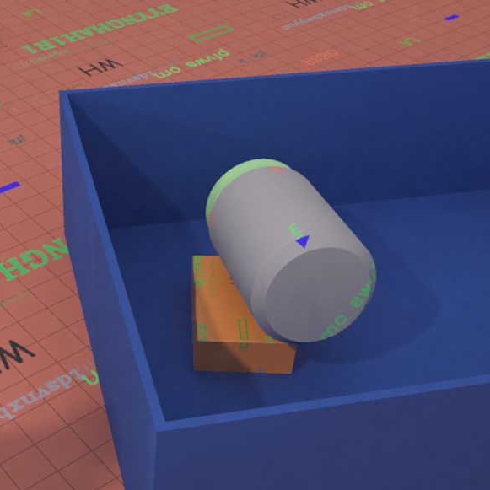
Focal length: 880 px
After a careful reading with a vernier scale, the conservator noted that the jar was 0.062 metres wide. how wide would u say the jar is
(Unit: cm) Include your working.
Physical span ≈ 6.2 cm, as given
No estimate is needed, so the answer is 6.2 cm.
